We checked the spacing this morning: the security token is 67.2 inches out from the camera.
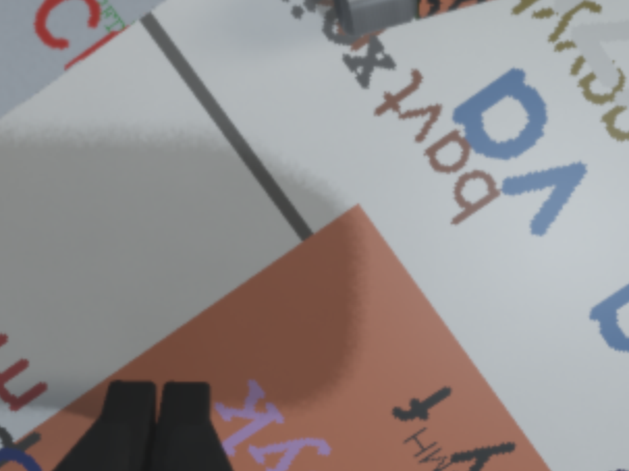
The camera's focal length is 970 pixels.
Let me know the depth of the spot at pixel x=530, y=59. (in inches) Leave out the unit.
5.8

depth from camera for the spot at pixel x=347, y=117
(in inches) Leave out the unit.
5.8

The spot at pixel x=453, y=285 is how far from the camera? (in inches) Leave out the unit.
6.1

